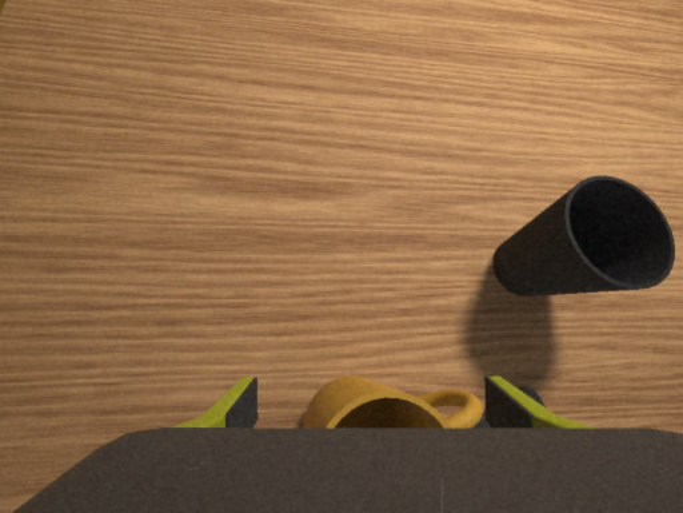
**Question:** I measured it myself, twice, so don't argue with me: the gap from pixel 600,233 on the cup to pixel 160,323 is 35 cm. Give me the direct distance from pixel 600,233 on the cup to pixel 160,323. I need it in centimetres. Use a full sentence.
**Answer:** Going straight from pixel 600,233 on the cup to pixel 160,323 covers 35 cm.

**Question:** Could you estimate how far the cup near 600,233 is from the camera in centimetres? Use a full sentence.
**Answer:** The range from the camera to the cup near 600,233 is 25.2 cm.

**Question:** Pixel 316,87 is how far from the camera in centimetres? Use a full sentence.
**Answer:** The z-distance from the camera to pixel 316,87 is 32.7 cm.

